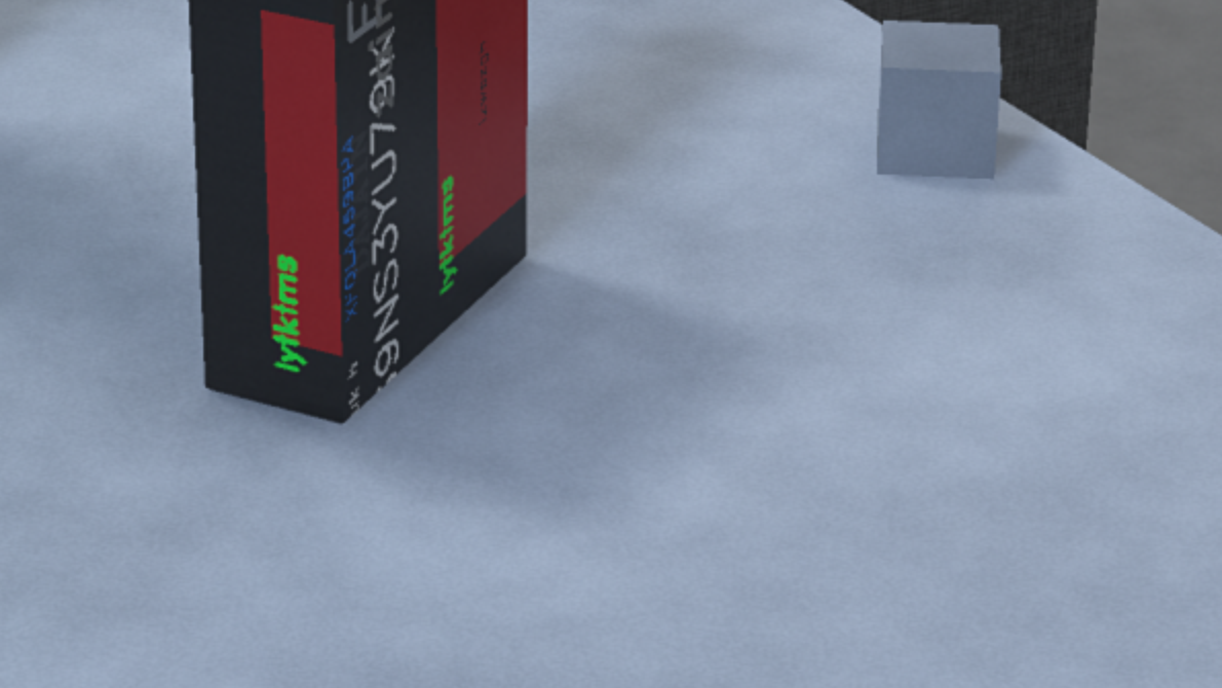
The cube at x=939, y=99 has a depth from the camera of 64.5 cm.
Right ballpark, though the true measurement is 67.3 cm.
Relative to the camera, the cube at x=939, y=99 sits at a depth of 67.3 cm.
